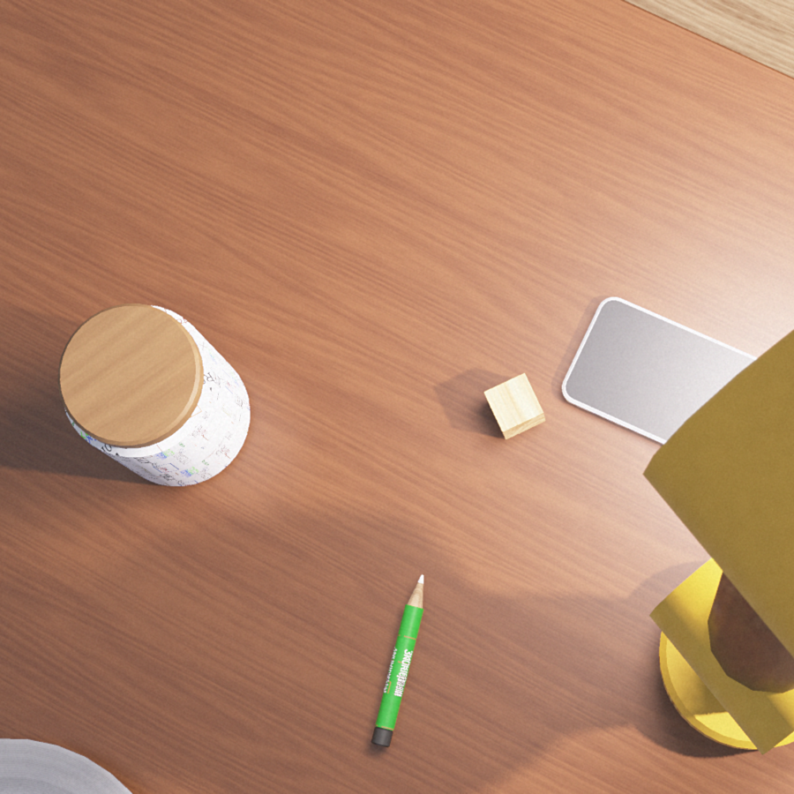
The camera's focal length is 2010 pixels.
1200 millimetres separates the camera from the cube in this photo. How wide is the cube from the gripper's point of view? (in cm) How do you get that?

Distance = 120.0 cm, as given
Opposite edges: (495, 415), (535, 396)
Apparent size = sqrt((535 - 495)^2 + (415 - 396)^2) = 44 px
Physical size = distance * apparent size / focal length = 120.0 * 44 / 2010 = 2.6 cm
